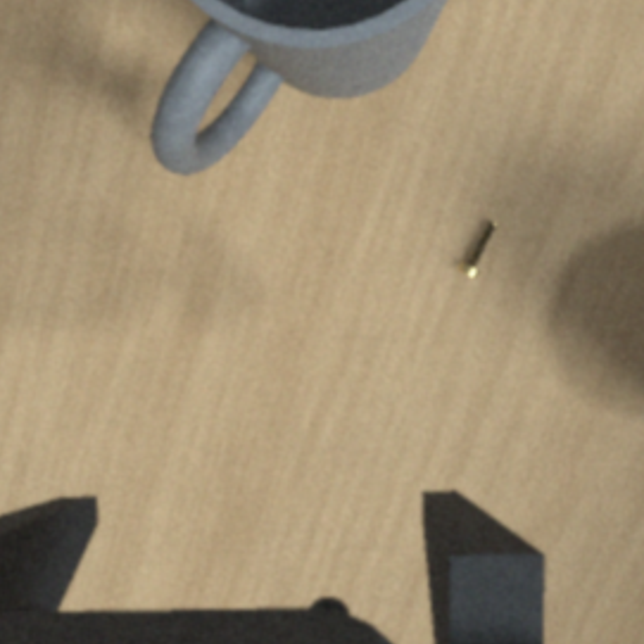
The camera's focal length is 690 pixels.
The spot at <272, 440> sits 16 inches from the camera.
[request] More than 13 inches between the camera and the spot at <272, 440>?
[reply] yes
